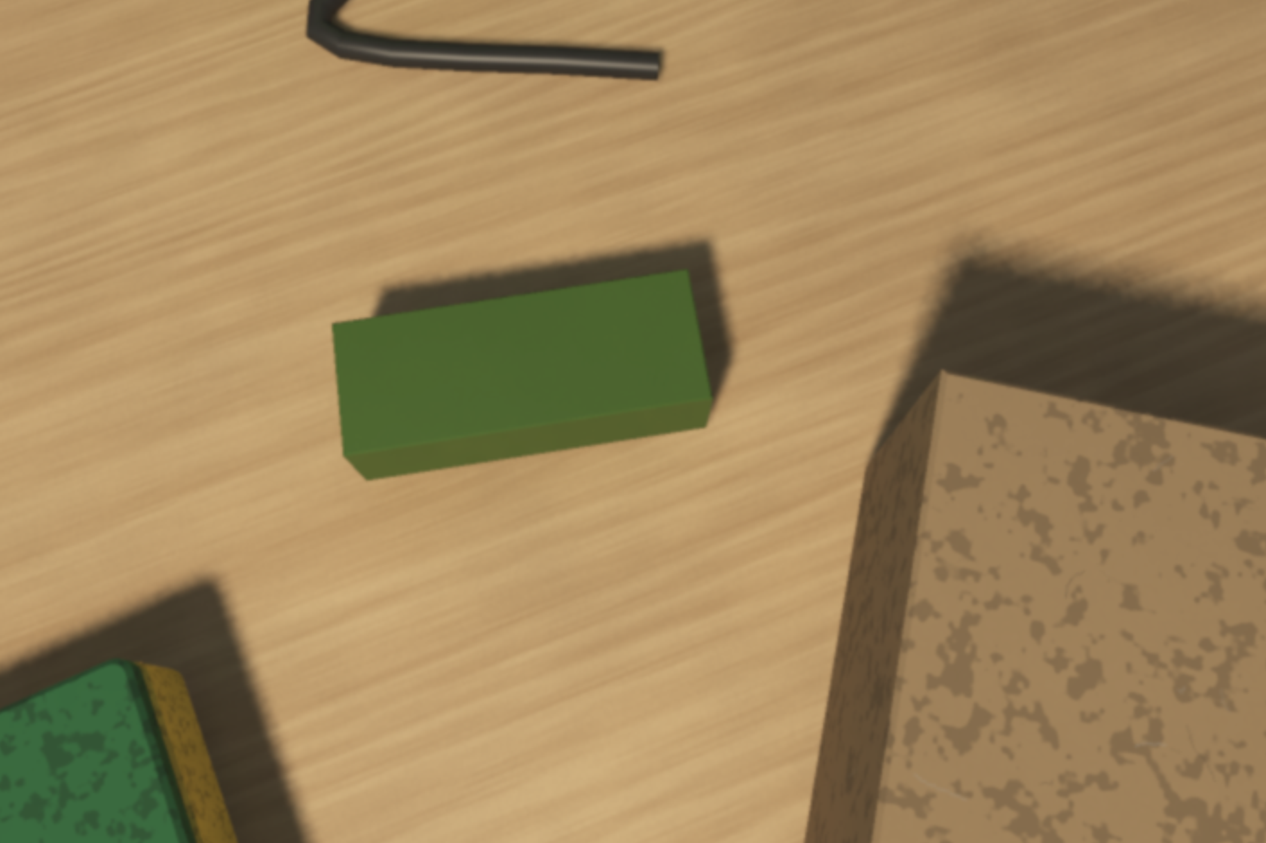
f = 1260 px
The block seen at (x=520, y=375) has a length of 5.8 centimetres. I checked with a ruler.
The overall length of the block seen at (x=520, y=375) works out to 5.8 centimetres.
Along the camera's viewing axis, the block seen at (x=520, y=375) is 20.1 centimetres out.
